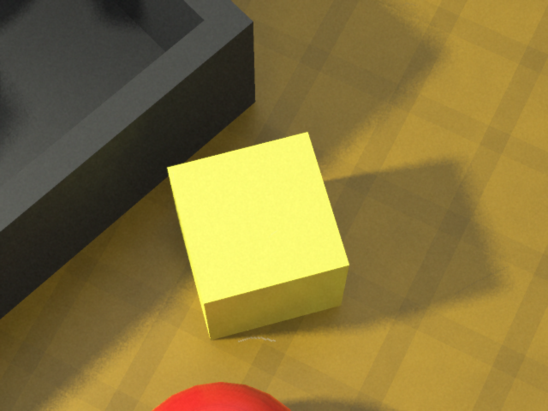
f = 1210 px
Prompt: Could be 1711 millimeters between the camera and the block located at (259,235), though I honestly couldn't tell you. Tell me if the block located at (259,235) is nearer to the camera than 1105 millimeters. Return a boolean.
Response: true

